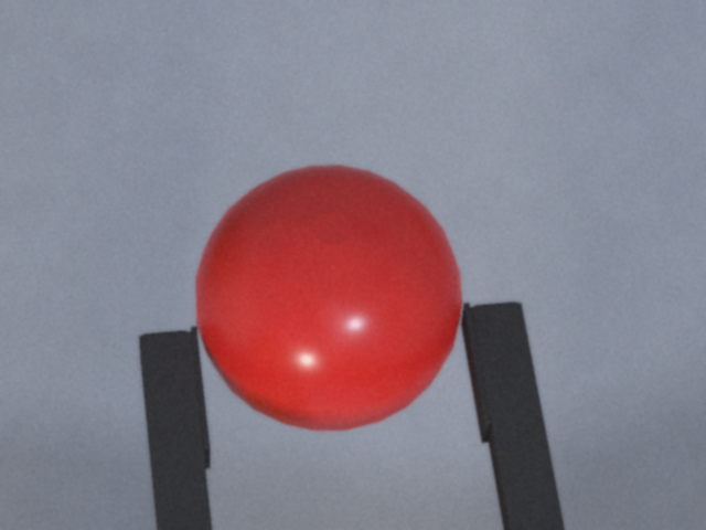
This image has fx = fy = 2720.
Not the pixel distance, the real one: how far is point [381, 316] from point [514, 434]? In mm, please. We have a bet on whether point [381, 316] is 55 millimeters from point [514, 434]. My estimate is 47 millimeters.
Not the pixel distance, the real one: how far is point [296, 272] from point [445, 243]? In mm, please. It's about 45 millimeters.
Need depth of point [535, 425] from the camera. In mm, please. 693 millimeters or so.
